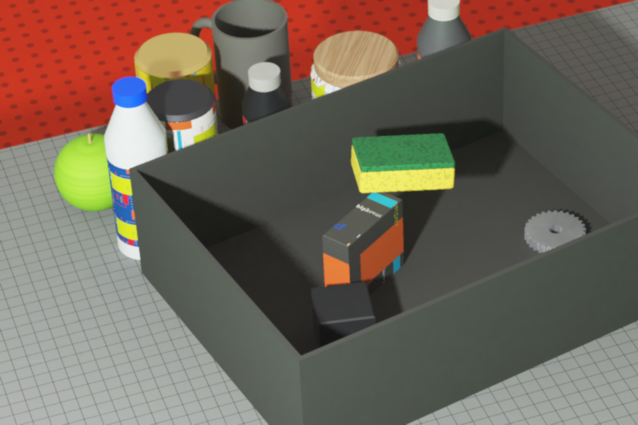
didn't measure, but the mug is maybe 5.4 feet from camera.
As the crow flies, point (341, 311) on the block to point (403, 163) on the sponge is 0.5 feet.
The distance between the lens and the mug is 6.7 feet.
